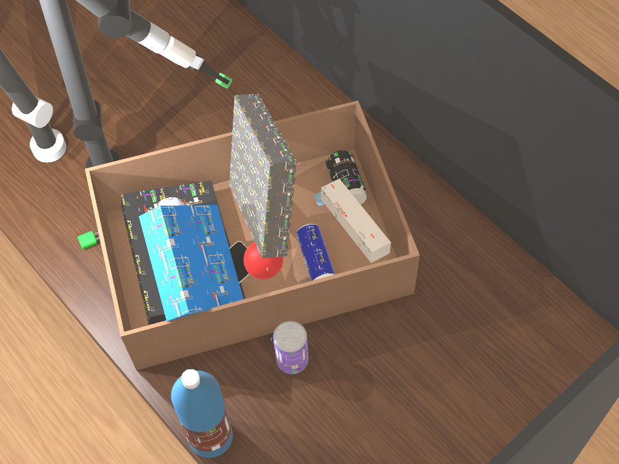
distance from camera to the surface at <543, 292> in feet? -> ~6.9 ft
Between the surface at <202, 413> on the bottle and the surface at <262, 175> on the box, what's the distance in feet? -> ~1.5 ft
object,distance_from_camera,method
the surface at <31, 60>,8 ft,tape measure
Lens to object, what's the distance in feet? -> 8 ft
